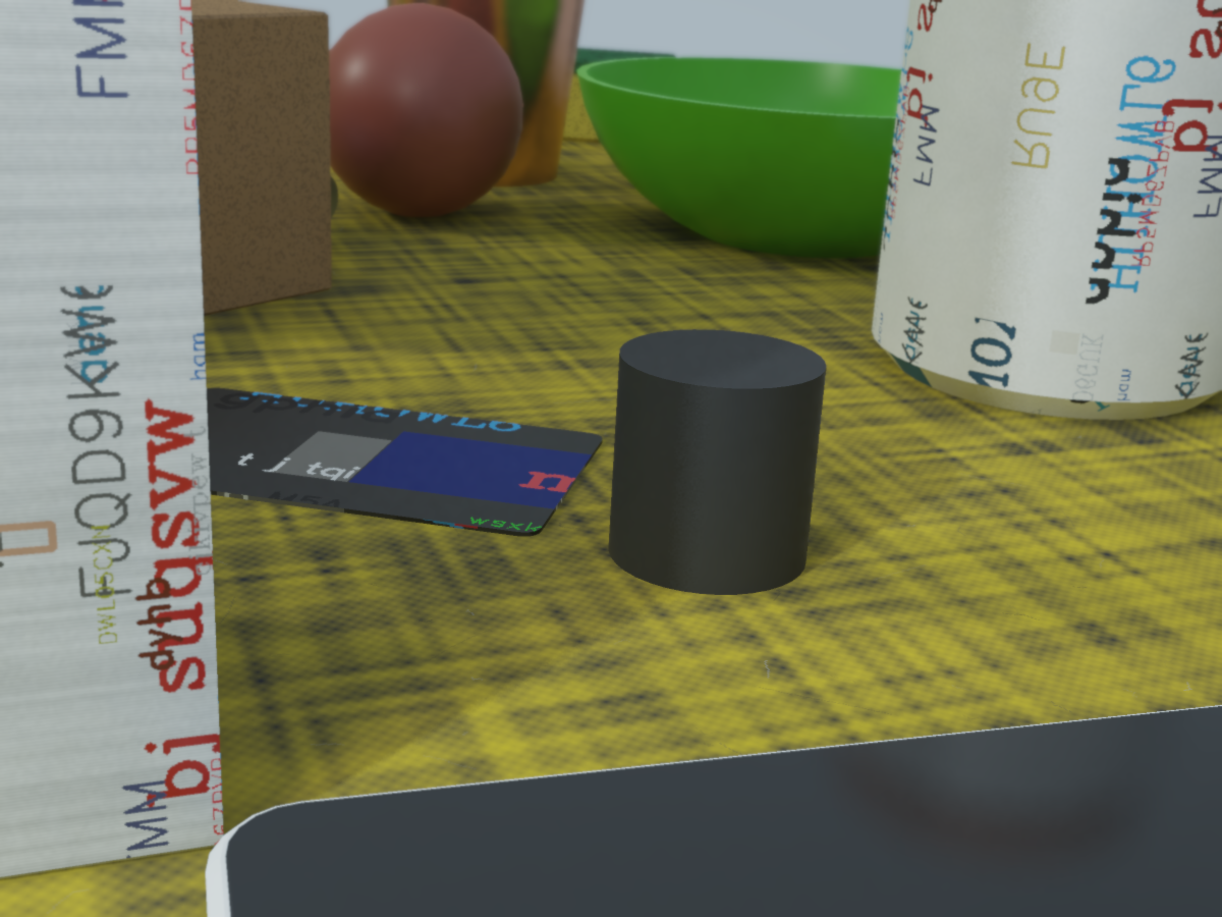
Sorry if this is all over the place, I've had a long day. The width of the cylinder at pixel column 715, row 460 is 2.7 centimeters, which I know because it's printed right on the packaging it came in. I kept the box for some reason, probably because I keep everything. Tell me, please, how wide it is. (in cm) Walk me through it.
Real span = 2.7 cm, as given
No estimate is needed, so the answer is 2.7 cm.
